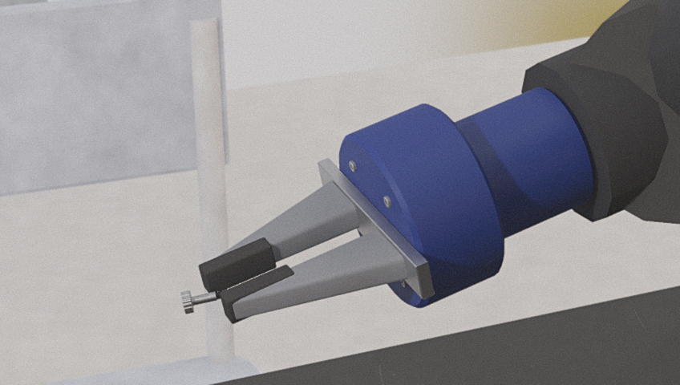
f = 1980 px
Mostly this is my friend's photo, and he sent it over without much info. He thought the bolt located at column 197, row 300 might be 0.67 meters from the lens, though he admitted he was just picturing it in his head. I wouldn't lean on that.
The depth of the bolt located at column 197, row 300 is 0.833 meters.
